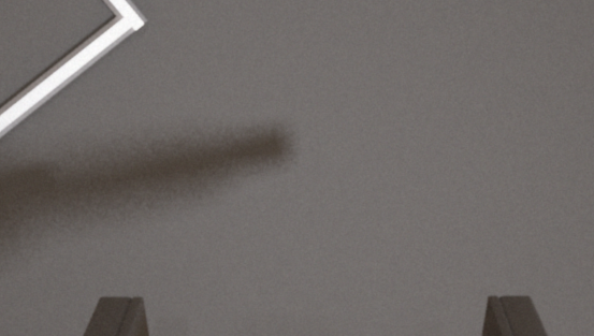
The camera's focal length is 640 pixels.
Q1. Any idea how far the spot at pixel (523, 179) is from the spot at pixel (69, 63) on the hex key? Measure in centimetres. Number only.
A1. 18.7

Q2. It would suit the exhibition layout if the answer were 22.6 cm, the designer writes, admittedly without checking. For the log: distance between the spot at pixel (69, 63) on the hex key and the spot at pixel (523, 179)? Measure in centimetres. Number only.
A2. 18.7

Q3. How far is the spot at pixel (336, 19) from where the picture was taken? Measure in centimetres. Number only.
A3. 23.4

